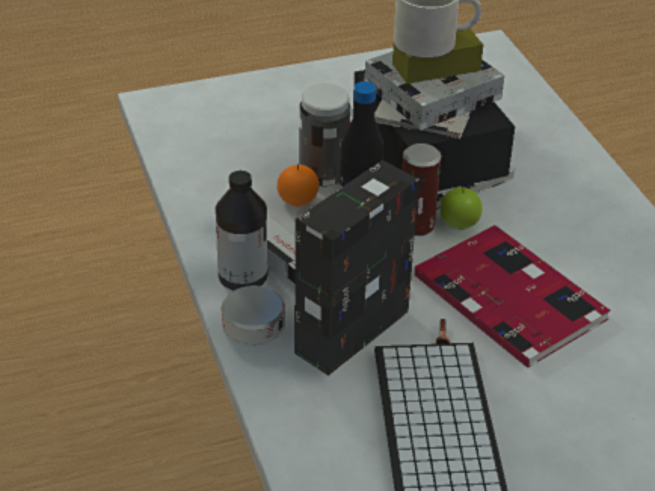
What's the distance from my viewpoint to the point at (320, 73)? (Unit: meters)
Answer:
2.2
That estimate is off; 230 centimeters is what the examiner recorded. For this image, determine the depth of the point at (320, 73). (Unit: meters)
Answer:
2.3
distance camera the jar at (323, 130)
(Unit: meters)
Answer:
1.97
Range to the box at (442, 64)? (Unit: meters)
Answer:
1.96
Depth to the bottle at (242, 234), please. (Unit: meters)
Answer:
1.78
